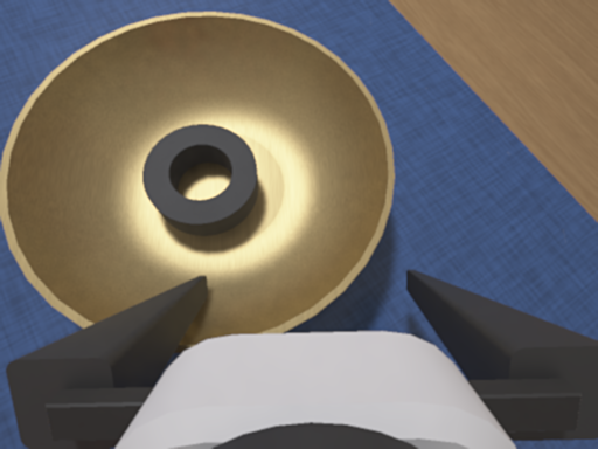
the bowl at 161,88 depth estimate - 0.197 m
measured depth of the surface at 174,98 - 0.2 m
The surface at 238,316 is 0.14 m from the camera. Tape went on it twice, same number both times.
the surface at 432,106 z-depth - 0.215 m
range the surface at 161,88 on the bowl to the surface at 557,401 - 0.204 m
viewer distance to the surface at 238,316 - 0.14 m
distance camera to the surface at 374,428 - 0.043 m
